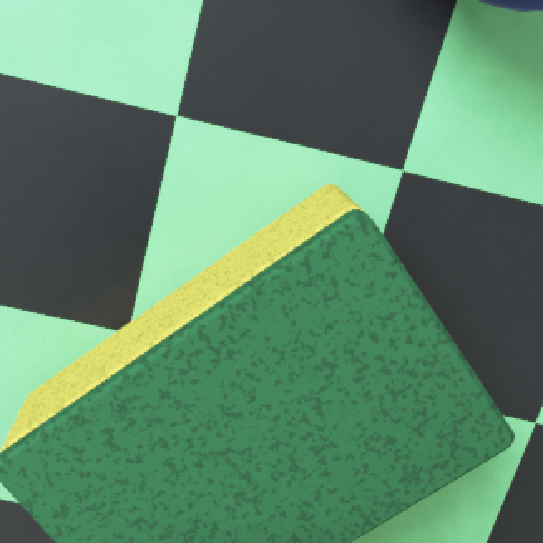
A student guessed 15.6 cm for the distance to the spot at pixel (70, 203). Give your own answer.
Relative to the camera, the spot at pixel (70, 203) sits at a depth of 18 cm.
